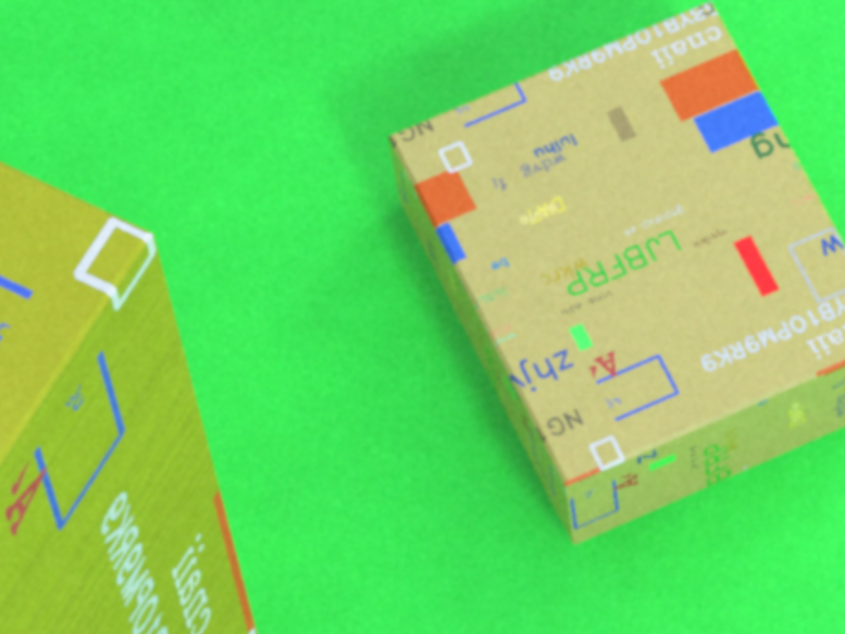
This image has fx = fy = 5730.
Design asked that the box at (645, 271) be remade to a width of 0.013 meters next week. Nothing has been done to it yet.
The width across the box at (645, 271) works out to 0.073 meters.
